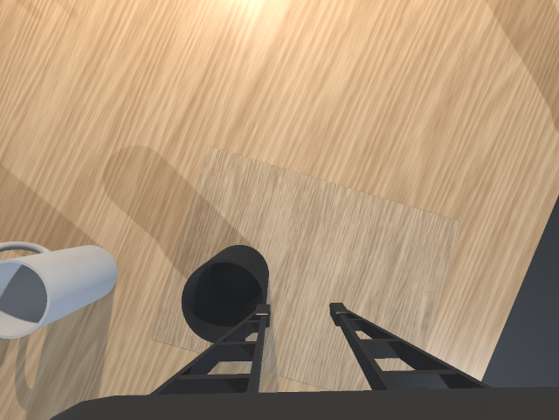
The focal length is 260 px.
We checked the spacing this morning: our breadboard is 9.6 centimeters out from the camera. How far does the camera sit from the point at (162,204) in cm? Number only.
36.8
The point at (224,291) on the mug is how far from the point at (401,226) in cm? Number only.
27.1
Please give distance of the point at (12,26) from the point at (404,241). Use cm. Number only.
64.2
